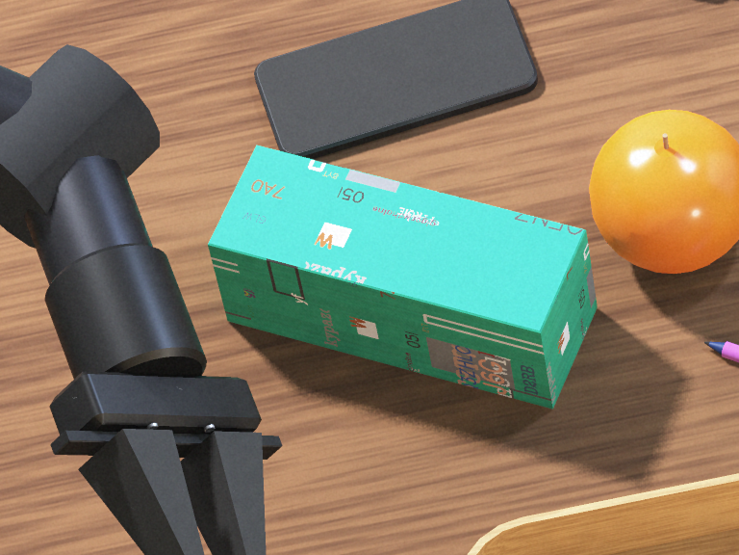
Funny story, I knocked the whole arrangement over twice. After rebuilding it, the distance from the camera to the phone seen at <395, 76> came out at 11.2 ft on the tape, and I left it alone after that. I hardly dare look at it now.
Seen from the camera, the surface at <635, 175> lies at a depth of 10.6 ft.
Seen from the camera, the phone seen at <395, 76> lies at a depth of 11.2 ft.
